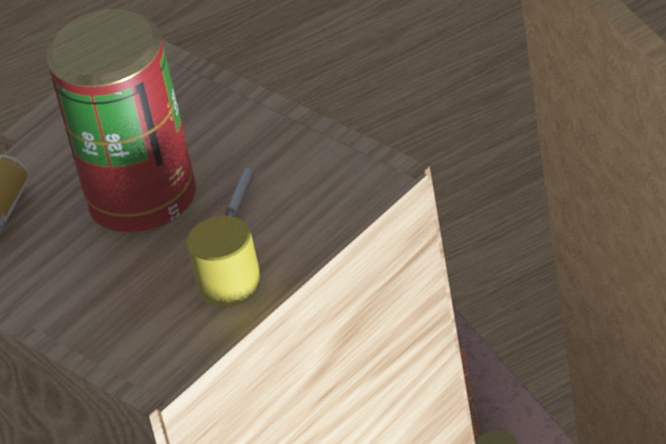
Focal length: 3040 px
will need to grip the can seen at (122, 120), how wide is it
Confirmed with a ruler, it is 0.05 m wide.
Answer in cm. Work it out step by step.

Real size ≈ 5.0 cm (given)
So the width is 5.0 cm.
